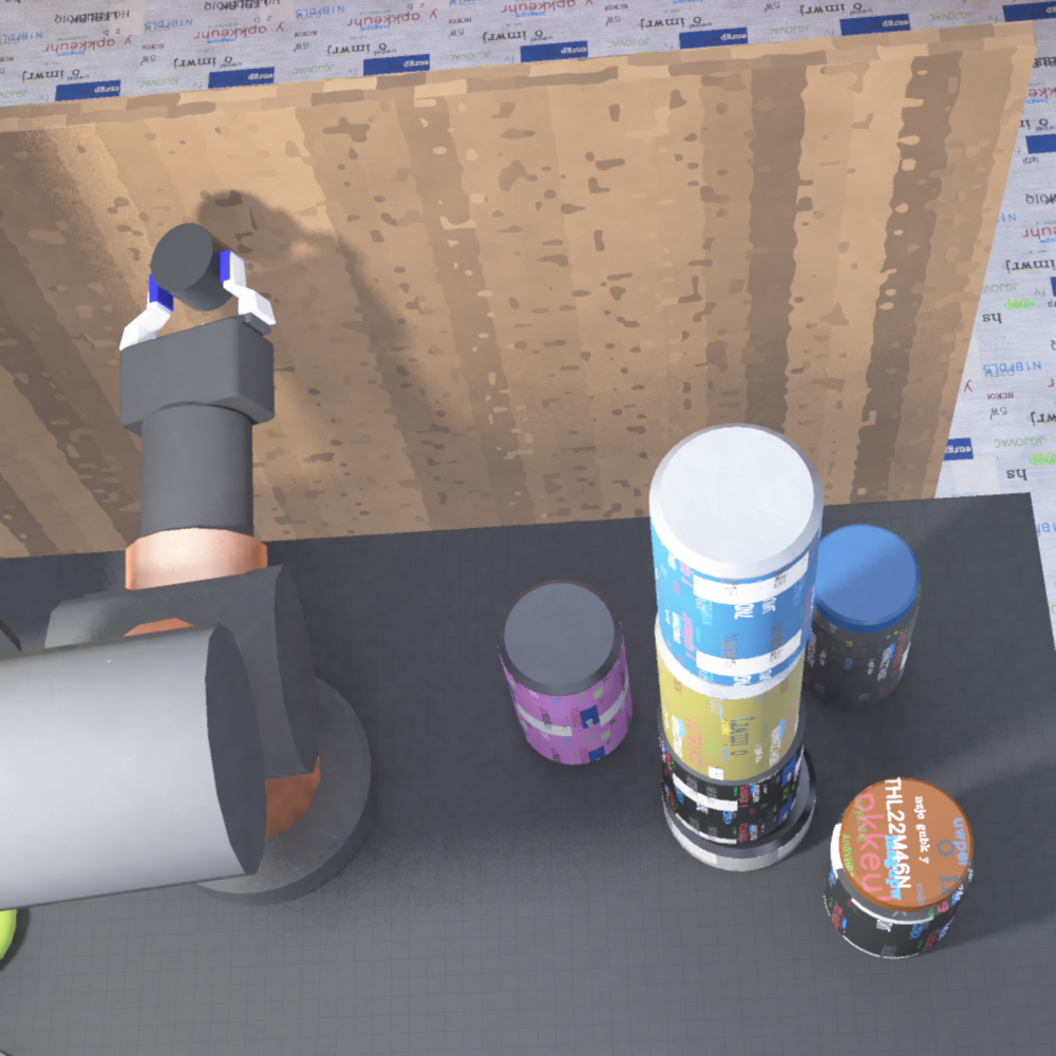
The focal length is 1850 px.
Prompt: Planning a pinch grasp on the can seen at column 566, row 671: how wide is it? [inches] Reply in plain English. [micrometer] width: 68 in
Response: 68 in can't be right. It looks like about 2.5 in.

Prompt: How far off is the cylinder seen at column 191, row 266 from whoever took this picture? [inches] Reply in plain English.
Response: Estimated at 42.9 in.

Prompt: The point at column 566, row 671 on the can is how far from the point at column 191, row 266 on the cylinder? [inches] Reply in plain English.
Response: roughly 13.4 in

